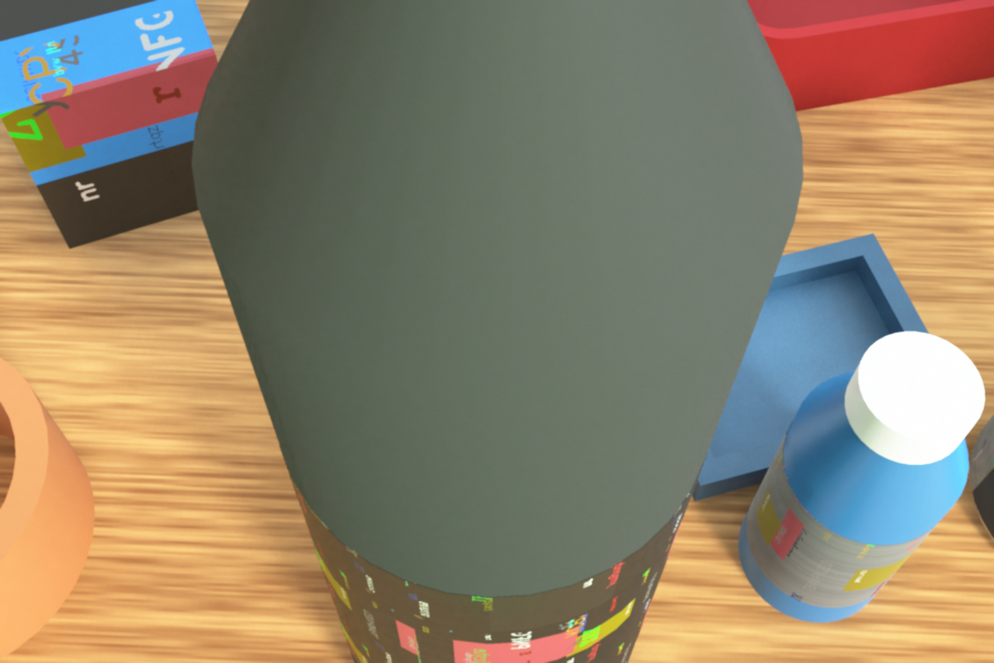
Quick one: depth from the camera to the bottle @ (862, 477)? about 29.8 cm
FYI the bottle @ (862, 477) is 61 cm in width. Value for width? It looks closer to 4.5 cm, so I'd double-check that 61 cm.
